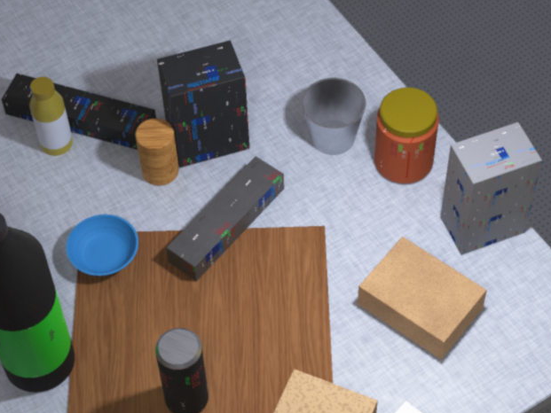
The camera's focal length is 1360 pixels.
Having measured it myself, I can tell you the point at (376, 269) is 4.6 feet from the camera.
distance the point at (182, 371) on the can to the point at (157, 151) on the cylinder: 0.9 feet
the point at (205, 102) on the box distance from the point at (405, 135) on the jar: 0.7 feet
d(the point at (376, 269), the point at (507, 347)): 0.5 feet
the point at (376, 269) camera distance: 4.6 feet
